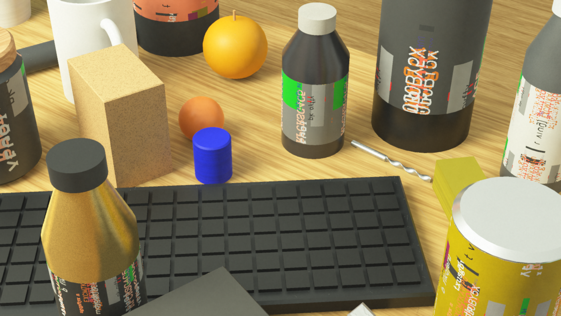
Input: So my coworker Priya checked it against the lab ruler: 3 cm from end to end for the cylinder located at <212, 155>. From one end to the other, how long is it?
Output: It's 3 cm, as stated.
